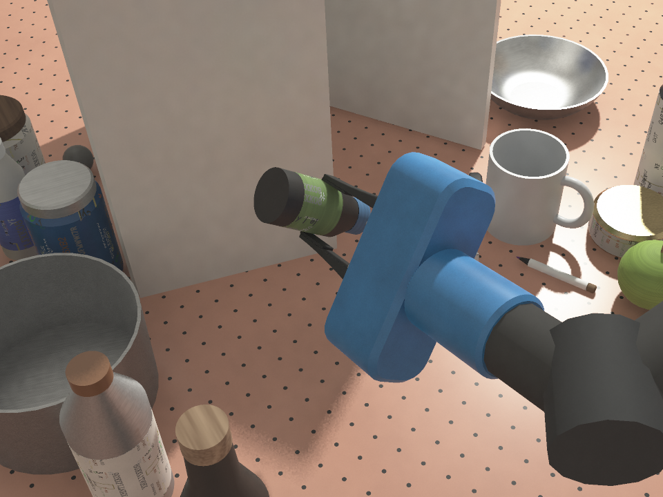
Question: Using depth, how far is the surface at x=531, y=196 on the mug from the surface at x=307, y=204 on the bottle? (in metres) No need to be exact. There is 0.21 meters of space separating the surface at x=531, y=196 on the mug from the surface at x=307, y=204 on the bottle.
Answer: Taking depth into account, the surface at x=531, y=196 on the mug and the surface at x=307, y=204 on the bottle are 0.21 meters apart.

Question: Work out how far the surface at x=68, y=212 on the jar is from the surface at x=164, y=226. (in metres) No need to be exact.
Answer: The 3D distance between the surface at x=68, y=212 on the jar and the surface at x=164, y=226 comes to 0.06 meters.

